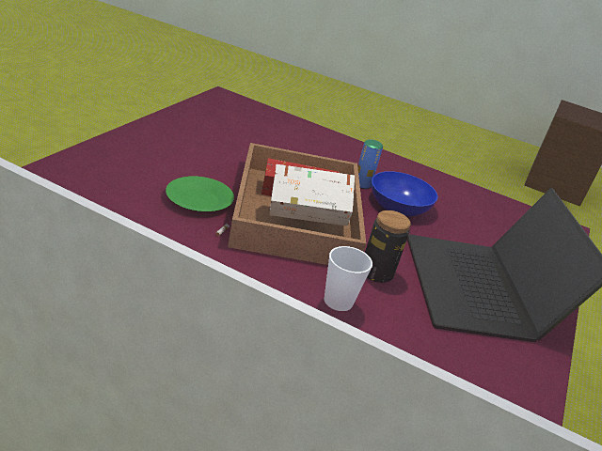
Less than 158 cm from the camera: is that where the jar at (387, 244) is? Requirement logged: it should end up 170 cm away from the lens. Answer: Yes
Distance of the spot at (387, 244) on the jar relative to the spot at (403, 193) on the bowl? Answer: In the real scene, the spot at (403, 193) on the bowl and the spot at (387, 244) on the jar are separated by 45 cm, point to point.
